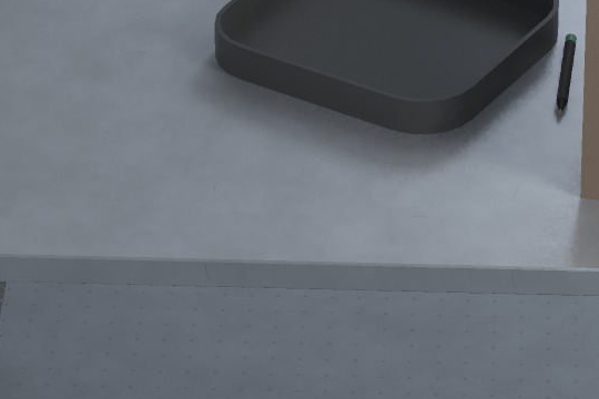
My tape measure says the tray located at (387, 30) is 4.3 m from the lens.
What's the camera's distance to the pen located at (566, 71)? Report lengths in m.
~4.22 m
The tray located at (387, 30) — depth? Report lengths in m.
4.3 m
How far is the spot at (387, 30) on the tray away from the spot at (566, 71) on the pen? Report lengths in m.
~0.18 m
